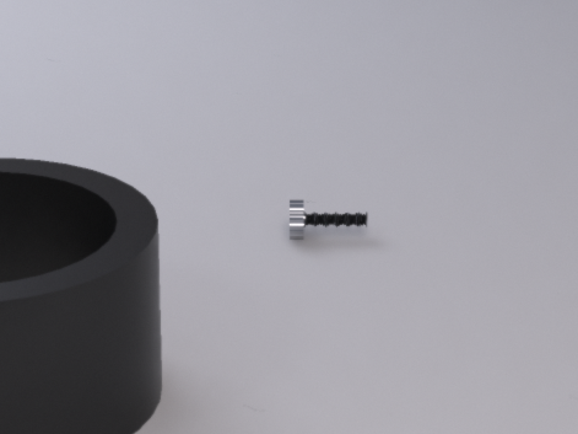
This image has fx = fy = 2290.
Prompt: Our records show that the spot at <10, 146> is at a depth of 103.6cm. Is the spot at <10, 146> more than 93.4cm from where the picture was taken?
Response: Yes

